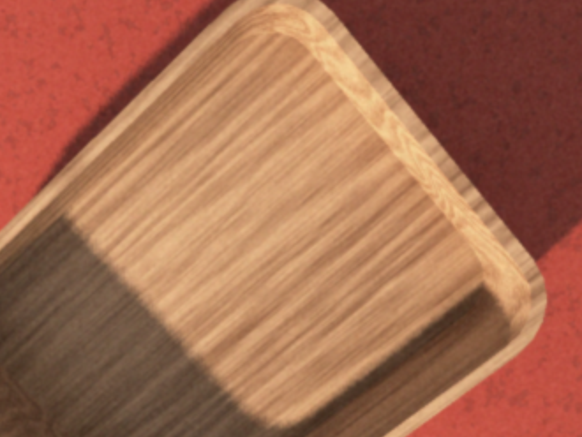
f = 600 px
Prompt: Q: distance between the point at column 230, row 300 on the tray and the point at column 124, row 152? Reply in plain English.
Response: roughly 0.066 meters

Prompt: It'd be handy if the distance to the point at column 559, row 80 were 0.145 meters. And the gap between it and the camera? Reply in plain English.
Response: 0.226 meters, roughly.

